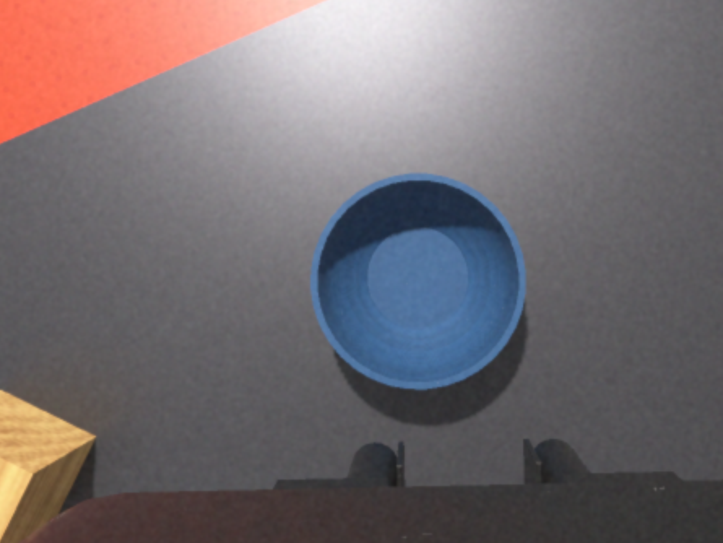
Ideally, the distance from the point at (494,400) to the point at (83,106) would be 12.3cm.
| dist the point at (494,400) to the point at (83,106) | 25cm |
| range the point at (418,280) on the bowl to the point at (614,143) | 11.8cm |
